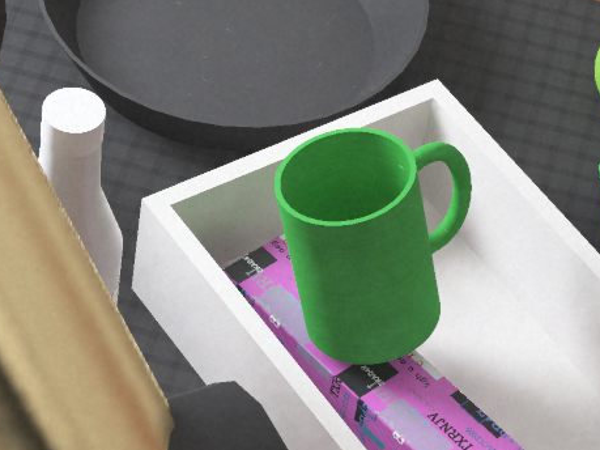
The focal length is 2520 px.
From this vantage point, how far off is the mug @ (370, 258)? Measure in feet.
4.2
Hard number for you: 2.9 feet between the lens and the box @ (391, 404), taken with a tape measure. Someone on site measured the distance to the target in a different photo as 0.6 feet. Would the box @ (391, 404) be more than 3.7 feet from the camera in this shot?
no
